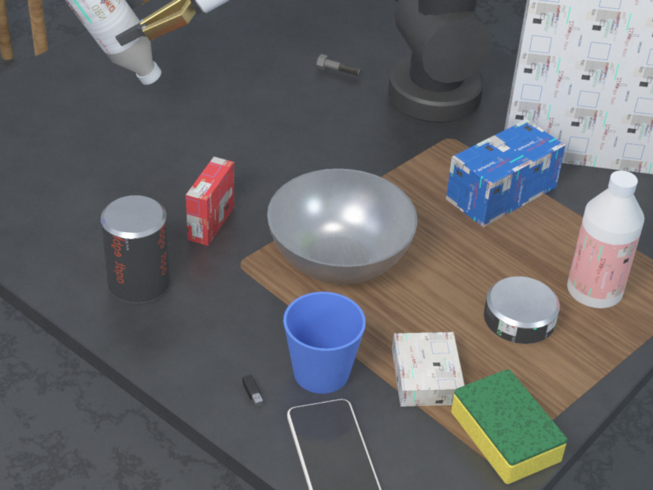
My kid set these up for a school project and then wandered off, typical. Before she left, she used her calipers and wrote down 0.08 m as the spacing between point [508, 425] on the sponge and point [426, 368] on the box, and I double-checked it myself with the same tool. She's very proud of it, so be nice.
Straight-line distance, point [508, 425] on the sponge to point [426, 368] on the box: 0.08 m.
